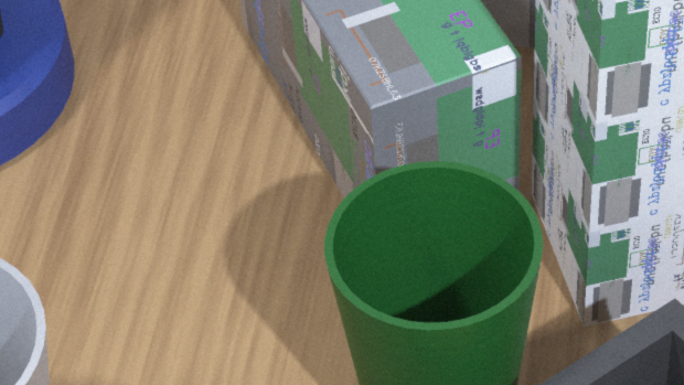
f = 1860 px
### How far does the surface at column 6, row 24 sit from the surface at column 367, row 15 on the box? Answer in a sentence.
A string stretched from the surface at column 367, row 15 on the box to the surface at column 6, row 24 would measure 18.5 centimeters.

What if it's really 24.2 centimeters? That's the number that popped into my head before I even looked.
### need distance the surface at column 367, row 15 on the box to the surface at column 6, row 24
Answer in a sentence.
The distance from the surface at column 367, row 15 on the box to the surface at column 6, row 24 is 18.5 centimeters.

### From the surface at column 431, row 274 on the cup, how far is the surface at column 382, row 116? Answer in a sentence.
The surface at column 431, row 274 on the cup and the surface at column 382, row 116 are 6.4 centimeters apart.

